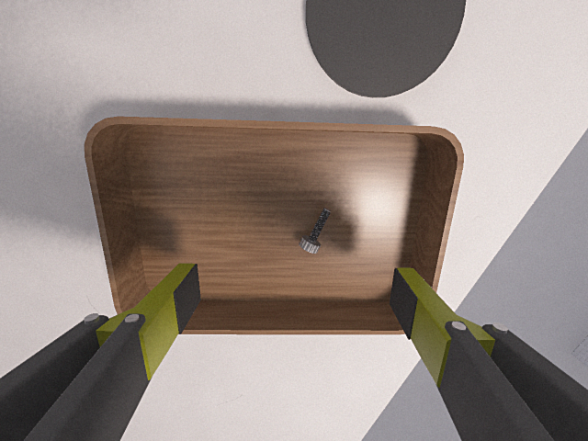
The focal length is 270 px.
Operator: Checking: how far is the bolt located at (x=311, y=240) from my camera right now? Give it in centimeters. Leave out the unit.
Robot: 18.3
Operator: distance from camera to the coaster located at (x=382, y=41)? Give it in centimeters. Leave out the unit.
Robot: 15.6
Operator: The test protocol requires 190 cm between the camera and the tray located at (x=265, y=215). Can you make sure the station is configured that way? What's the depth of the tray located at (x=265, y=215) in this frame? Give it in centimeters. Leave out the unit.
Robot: 18.7
